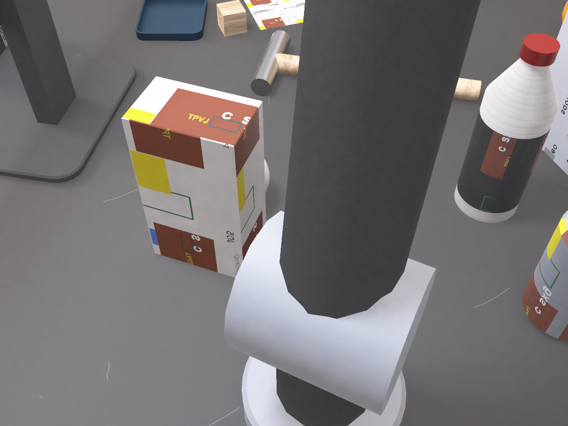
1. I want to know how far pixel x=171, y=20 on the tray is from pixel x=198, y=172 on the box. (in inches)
18.5
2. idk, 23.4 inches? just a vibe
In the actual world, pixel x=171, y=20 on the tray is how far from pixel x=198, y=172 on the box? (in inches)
18.5
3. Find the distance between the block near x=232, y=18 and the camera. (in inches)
33.7
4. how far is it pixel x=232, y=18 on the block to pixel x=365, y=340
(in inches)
24.3
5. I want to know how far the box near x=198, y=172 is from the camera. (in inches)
19.8
